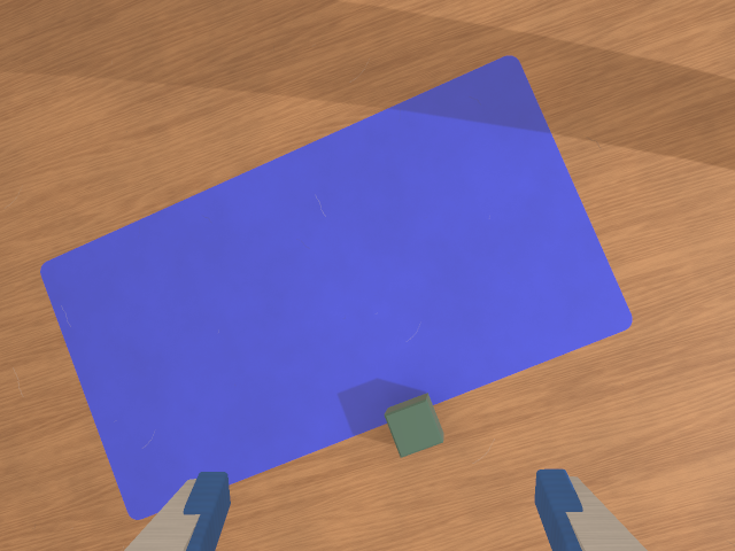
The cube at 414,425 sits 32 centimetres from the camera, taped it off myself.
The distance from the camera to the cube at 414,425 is 32 centimetres.
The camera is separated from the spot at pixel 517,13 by 34.3 centimetres.
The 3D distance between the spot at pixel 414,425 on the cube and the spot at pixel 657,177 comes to 17.8 centimetres.
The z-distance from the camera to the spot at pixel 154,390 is 36.2 centimetres.
